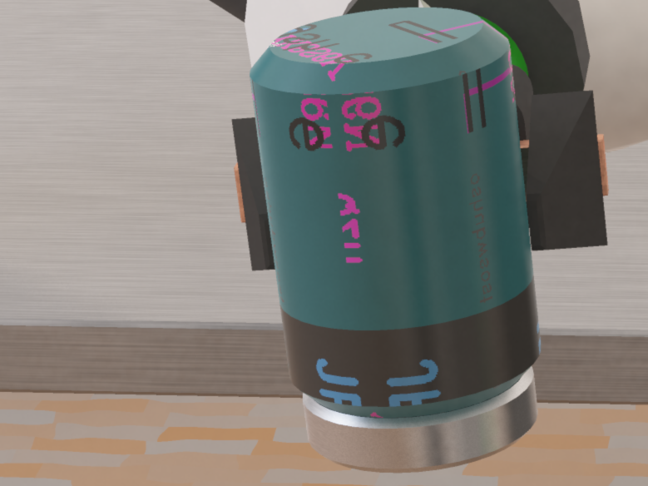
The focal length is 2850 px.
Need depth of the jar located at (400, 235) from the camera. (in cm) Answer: Approx. 69.9 centimetres
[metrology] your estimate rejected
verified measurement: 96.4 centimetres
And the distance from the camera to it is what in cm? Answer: 96.4 centimetres
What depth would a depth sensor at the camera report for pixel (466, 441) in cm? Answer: Approx. 99.4 centimetres
